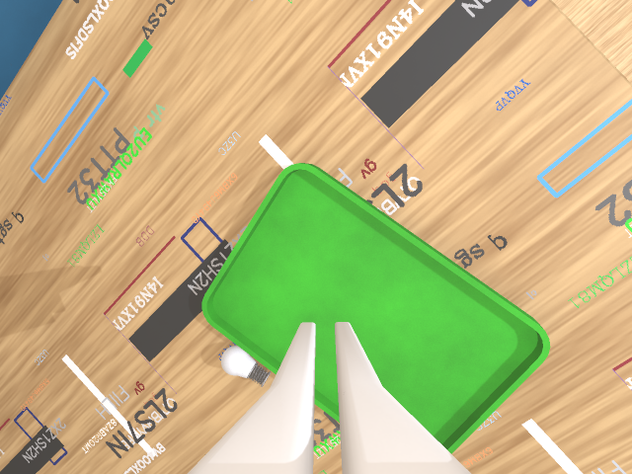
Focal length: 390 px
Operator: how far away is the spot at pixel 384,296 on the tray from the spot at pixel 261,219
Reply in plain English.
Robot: roughly 0.11 m
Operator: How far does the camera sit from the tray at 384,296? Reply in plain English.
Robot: 0.28 m or so.
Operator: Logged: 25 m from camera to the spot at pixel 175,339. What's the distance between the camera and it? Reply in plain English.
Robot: 25 m can't be right. It looks like about 0.33 m.
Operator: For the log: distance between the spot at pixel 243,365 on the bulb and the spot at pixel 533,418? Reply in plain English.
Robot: Roughly 0.21 m in a straight line.
